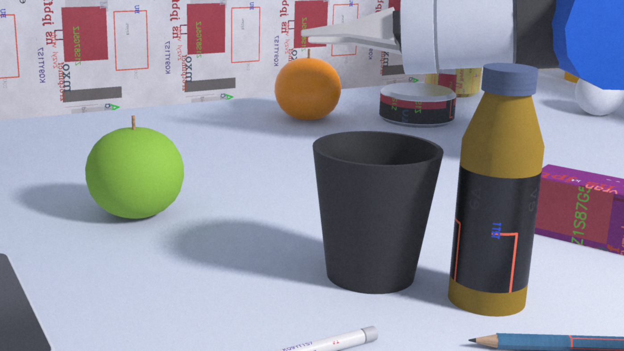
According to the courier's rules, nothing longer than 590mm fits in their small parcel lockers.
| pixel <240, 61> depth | 1276mm |
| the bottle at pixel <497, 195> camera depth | 460mm |
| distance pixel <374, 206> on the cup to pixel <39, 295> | 204mm |
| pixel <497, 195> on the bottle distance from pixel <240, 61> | 865mm |
